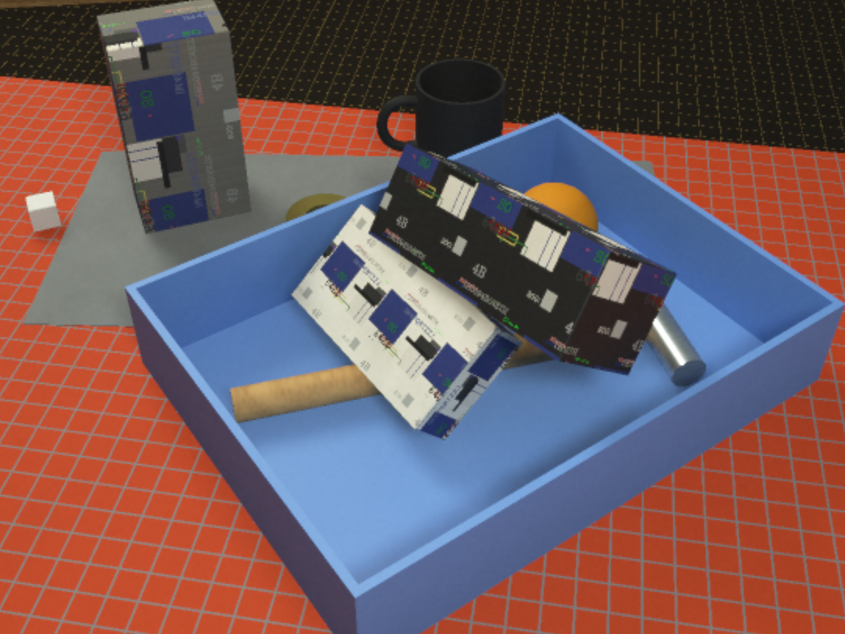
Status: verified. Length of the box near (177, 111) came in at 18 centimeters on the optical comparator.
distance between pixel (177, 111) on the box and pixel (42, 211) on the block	16 centimeters
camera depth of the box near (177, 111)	82 centimeters
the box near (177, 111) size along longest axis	18 centimeters
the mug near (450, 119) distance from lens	90 centimeters
